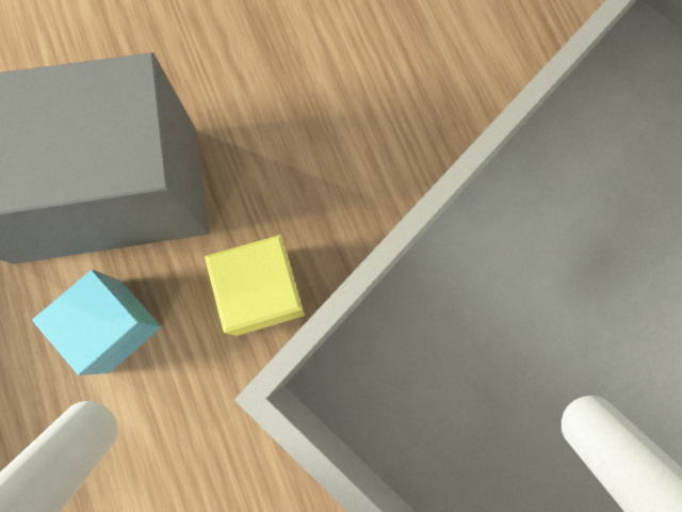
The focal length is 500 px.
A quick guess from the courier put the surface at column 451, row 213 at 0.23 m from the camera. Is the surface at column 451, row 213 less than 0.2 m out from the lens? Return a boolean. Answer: true
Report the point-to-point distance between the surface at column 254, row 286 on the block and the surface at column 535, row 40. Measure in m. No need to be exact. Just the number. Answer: 0.14
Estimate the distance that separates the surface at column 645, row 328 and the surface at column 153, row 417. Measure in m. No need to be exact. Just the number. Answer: 0.16
